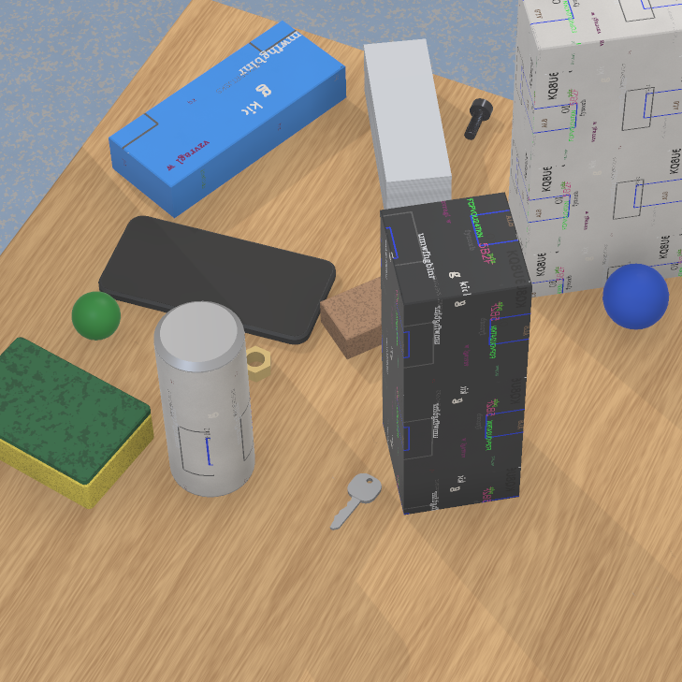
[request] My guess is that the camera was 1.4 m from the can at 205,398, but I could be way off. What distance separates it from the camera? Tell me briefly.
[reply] About 1.43 m from the camera.
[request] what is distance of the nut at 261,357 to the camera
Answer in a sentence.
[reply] Its depth is about 1.58 m.
